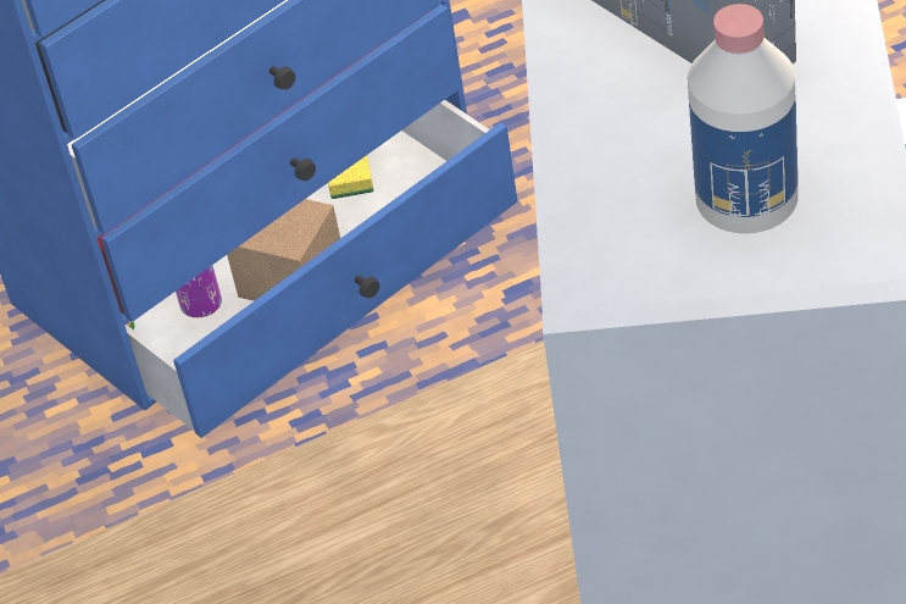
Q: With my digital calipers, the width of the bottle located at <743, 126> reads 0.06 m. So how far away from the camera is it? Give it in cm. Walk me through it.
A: Real span = 6.0 cm (as stated)
Edges: (690, 119), (795, 116)
Apparent span = sqrt((795 - 690)**2 + (119 - 116)**2) = 105 px
Focal length ~ 2680 px
Distance = focal length * real span / apparent span = 2680 * 6.0 / 105 = 153.1 cm
